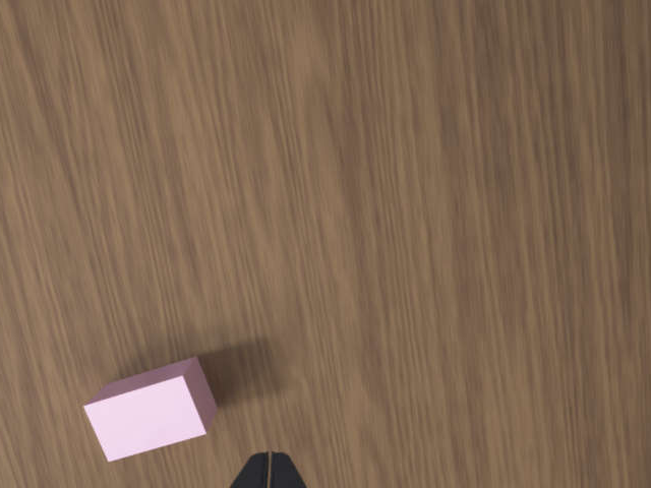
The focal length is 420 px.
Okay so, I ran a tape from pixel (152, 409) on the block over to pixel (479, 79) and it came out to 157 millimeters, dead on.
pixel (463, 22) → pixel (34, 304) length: 183 millimeters
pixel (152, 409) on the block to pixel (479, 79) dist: 157 millimeters
